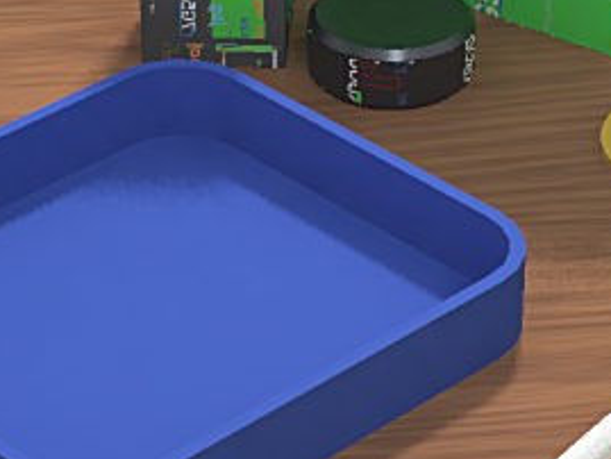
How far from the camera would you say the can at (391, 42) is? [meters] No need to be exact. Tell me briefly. Estimated at 1.6m.
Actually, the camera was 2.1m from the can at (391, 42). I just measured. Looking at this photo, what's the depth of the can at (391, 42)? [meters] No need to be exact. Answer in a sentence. It's 2.1m.
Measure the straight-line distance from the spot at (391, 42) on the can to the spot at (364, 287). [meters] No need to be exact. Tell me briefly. Straight line: 0.2m.
